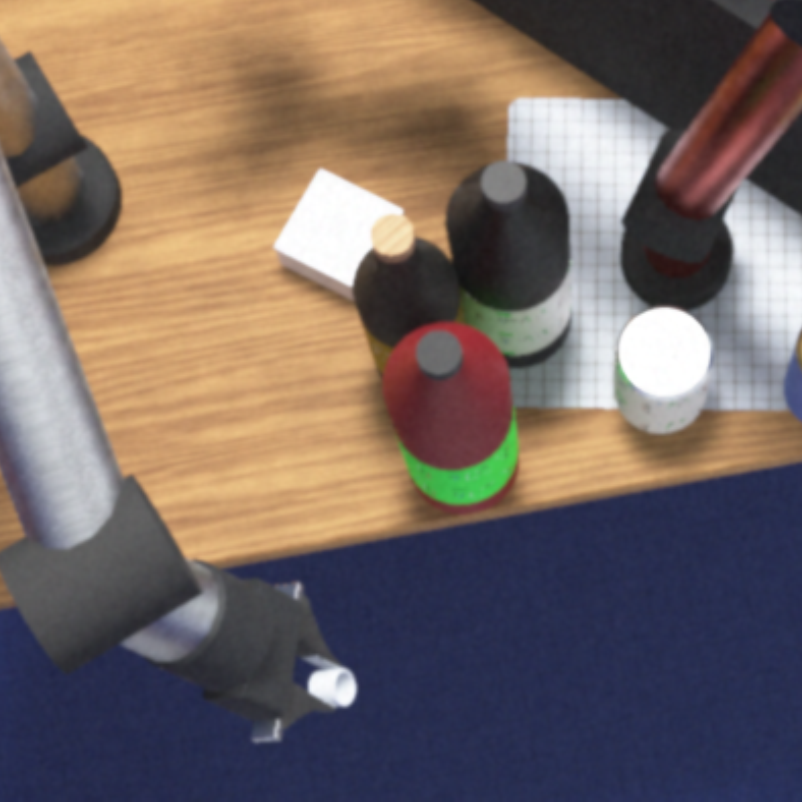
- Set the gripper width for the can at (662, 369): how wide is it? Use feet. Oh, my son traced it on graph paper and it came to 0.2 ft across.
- 0.2 ft wide.
